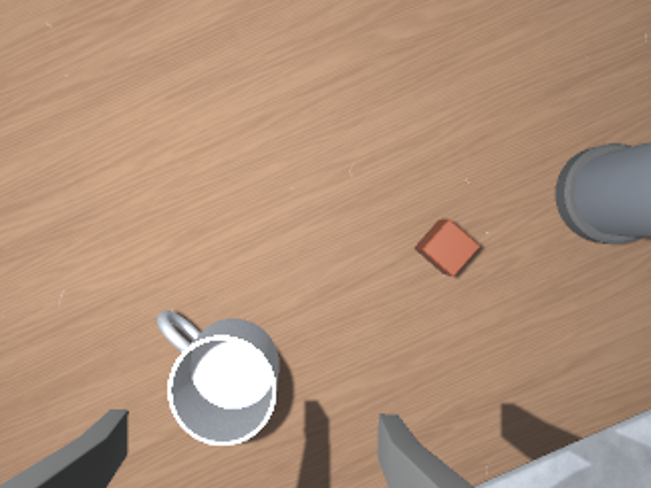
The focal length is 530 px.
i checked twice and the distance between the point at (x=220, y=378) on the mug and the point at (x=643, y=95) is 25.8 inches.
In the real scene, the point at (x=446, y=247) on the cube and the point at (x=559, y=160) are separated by 7.9 inches, point to point.
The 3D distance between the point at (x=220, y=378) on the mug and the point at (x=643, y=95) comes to 25.8 inches.
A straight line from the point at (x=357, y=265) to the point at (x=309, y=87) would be 9.5 inches long.
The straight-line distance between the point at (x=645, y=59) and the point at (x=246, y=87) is 20.4 inches.
